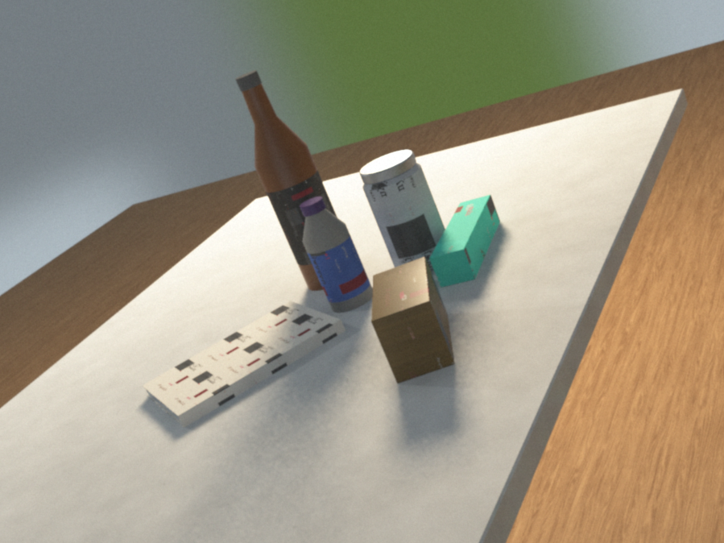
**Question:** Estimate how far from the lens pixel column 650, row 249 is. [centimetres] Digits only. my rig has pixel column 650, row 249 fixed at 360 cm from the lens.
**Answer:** 360

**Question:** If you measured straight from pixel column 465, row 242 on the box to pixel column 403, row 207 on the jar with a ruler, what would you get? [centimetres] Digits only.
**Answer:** 11

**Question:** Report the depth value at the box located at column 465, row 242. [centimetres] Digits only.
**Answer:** 135

